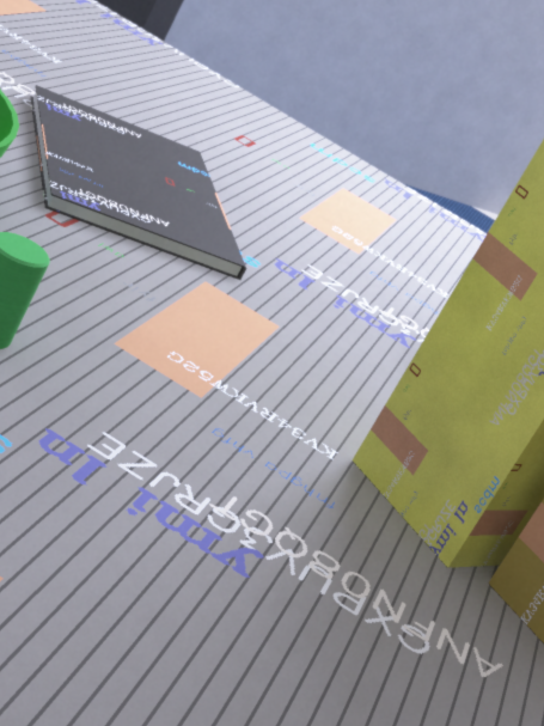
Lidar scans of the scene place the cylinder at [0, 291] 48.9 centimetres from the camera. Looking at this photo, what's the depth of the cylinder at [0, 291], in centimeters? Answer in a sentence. That's given as 48.9 centimetres.
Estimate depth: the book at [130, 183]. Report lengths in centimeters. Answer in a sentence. The depth is 69.6 centimetres.
